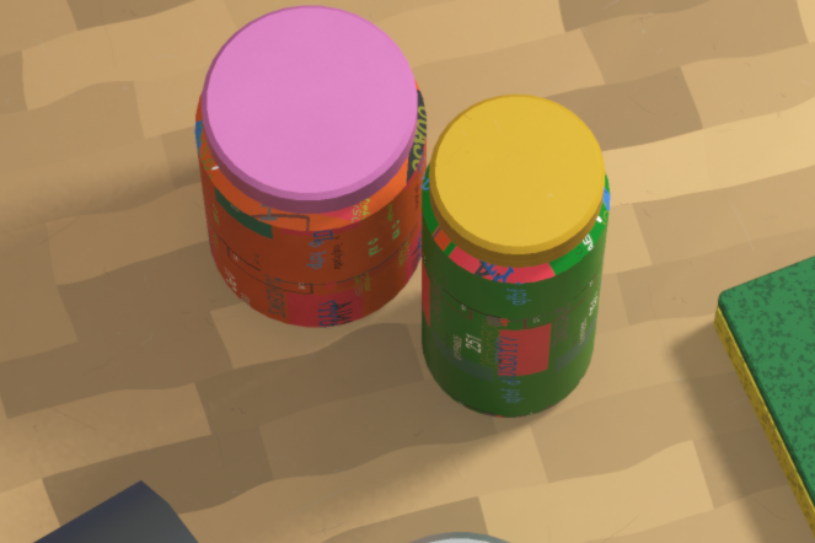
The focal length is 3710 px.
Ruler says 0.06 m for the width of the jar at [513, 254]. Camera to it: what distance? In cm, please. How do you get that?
Actual size = 6.0 cm (from the question)
Edges: (422, 256), (604, 256)
Apparent size = 604 − 422 = 182 px
Distance = focal length × actual size ÷ apparent size = 3710 × 6.0 ÷ 182 = 122.3 cm
